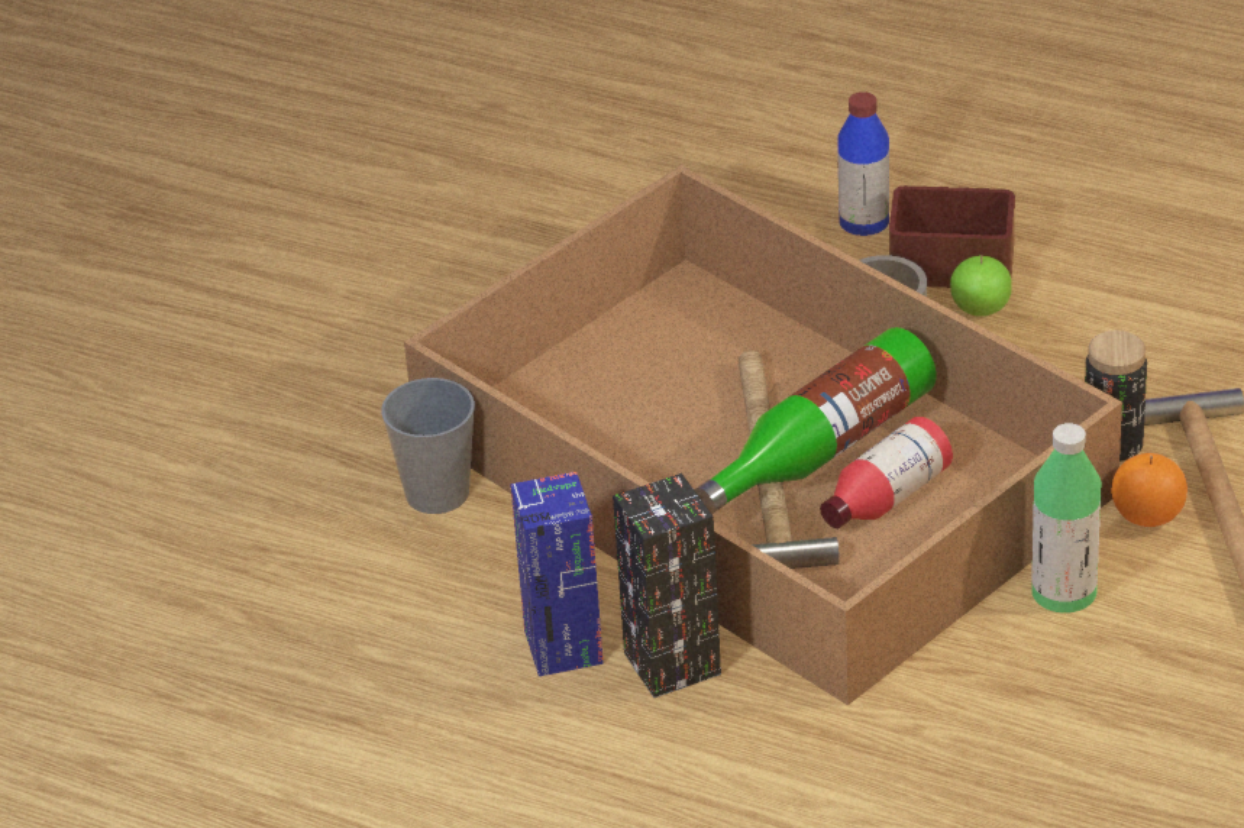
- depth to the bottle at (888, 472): 3.61 m
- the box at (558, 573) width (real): 0.07 m
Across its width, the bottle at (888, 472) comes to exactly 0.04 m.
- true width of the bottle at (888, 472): 0.04 m
